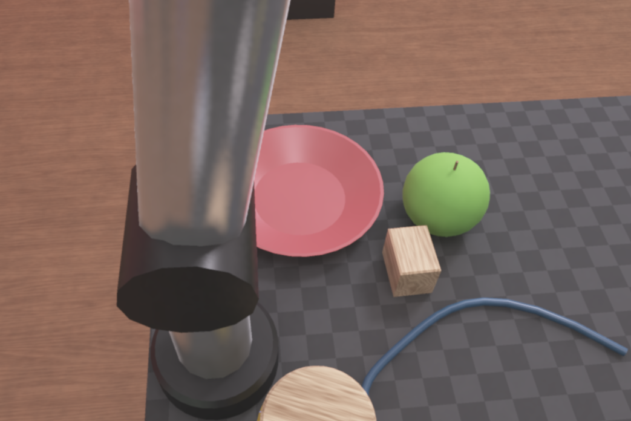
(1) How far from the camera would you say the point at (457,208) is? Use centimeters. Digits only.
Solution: 50.7
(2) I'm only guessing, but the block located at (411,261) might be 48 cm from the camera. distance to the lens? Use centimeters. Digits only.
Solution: 49.3
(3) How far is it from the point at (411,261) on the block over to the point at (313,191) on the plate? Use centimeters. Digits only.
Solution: 13.2
